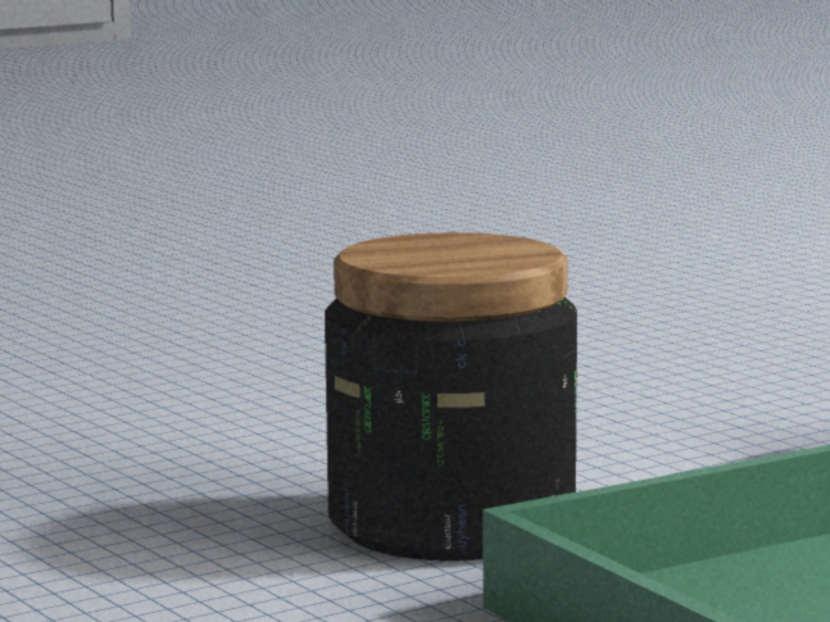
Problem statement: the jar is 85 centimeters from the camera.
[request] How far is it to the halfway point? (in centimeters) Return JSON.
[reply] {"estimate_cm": 42.5}
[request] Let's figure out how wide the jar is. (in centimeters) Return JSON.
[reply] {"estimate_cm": 8.8}
